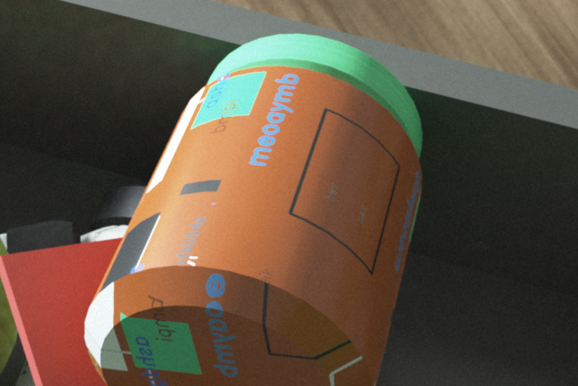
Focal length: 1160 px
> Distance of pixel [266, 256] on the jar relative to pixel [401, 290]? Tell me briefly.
Straight-line distance, pixel [266, 256] on the jar to pixel [401, 290]: 178 millimetres.
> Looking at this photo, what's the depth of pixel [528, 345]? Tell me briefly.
The distance between the lens and pixel [528, 345] is 410 millimetres.
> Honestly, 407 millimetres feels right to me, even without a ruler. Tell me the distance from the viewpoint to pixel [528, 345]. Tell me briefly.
Pixel [528, 345] is at a depth of 410 millimetres.
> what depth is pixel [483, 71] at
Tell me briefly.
Pixel [483, 71] is at a depth of 322 millimetres.
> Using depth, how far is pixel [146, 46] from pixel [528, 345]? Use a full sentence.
Taking depth into account, pixel [146, 46] and pixel [528, 345] are 172 millimetres apart.
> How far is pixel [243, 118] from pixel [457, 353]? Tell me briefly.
Between pixel [243, 118] and pixel [457, 353], the distance is 163 millimetres.
